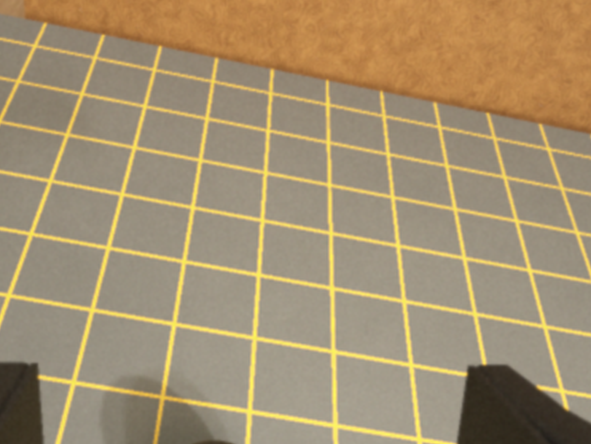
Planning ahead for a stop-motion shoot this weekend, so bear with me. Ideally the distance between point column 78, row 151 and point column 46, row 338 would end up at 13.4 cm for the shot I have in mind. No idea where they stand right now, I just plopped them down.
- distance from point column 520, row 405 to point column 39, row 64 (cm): 39.4
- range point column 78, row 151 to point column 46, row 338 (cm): 12.8
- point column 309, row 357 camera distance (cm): 31.9
